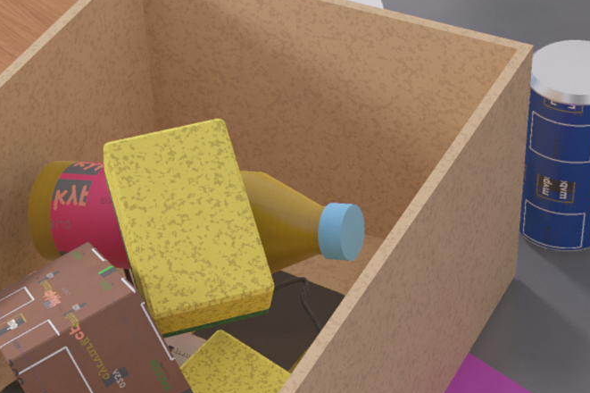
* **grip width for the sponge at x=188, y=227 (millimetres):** 67
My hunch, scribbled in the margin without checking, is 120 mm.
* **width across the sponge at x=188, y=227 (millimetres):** 67
